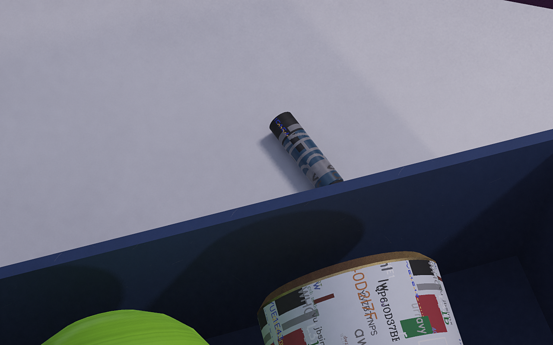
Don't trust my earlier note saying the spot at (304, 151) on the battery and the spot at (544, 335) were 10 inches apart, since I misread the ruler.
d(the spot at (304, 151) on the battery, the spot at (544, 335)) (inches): 6
